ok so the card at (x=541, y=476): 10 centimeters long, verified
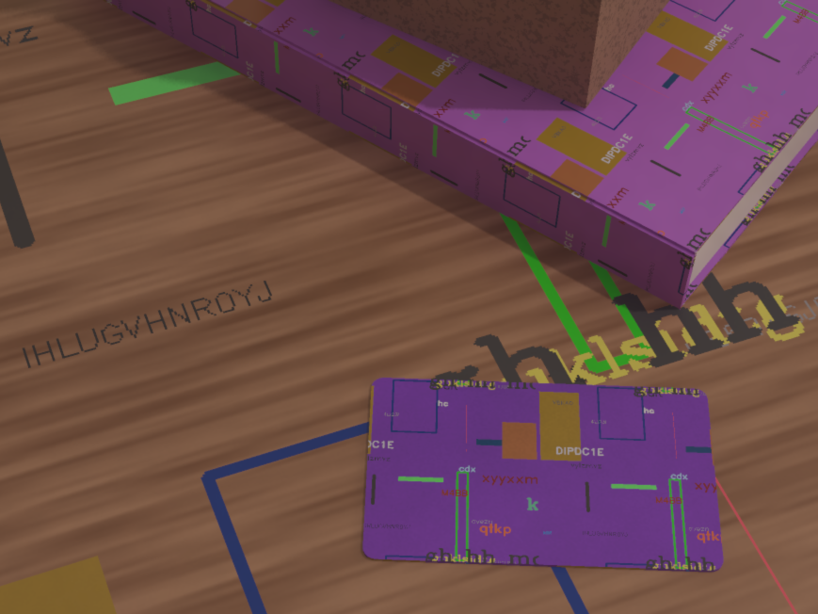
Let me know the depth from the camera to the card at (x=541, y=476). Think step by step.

Physical size ~ 10.0 cm, as given
Opposite edges: (367, 468), (714, 480)
Size in the image = sqrt((714 - 367)**2 + (480 - 468)**2) = 347 px
Focal length ~ 1610 px
Depth = focal length * physical size / size in the image = 1610 * 10.0 / 347 = 46.4 cm
